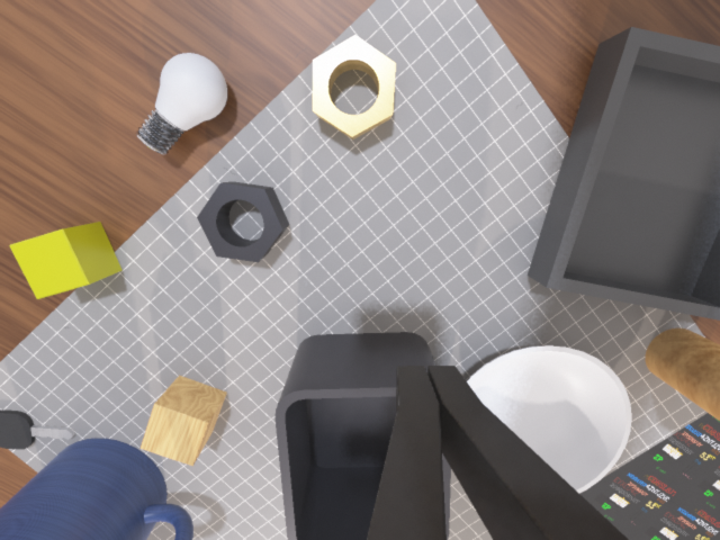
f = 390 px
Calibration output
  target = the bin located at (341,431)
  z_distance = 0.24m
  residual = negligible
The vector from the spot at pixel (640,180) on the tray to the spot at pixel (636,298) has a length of 0.061m.
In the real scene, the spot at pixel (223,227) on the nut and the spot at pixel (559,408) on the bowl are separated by 0.219m, point to point.
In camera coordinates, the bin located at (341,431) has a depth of 0.24m.
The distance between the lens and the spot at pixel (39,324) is 0.226m.
